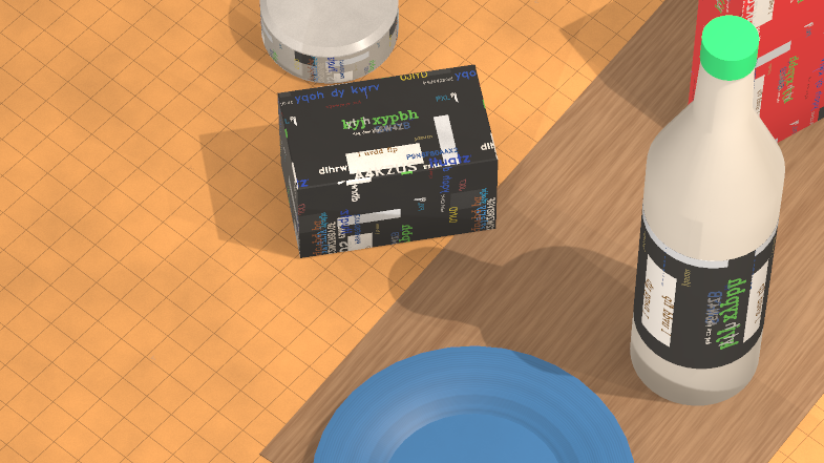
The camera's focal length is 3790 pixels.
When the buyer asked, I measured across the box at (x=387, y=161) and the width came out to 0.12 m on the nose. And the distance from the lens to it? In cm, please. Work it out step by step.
Physical size ≈ 12.0 cm (from the question)
Opposite edges: (284, 176), (493, 144)
Size in the image = sqrt((493 - 284)^2 + (176 - 144)^2) = 211 px
Distance from the camera = focal length * physical size / size in the image = 3790 * 12.0 / 211 = 215.5 cm
